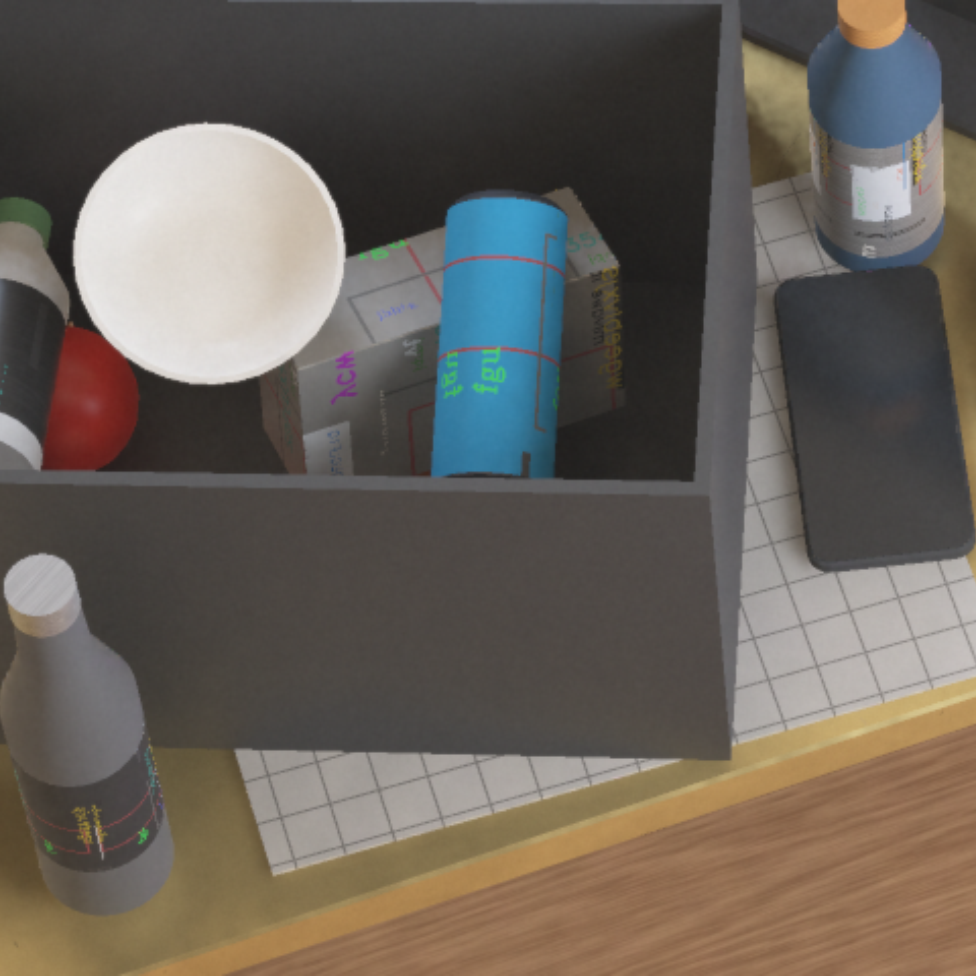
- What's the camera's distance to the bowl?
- about 9.3 feet
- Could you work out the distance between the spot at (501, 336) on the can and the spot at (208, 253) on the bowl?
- about 0.5 feet
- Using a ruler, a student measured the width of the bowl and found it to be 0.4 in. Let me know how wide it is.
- About 0.4 feet, going by the photo. Is 0.4 in a typo?
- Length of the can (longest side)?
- about 0.4 feet
